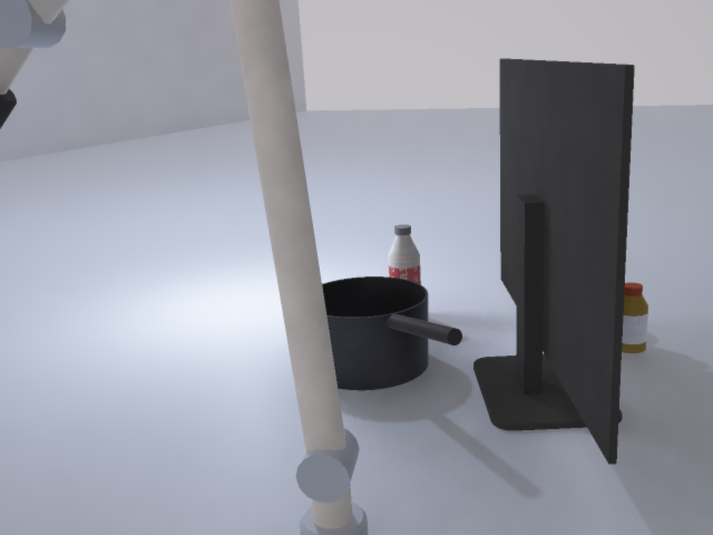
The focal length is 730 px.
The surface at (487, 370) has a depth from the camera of 1099 mm.
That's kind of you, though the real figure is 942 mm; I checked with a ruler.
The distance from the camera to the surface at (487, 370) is 942 mm.
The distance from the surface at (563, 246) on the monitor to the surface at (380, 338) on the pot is 269 mm.
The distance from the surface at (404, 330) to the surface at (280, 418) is 181 mm.
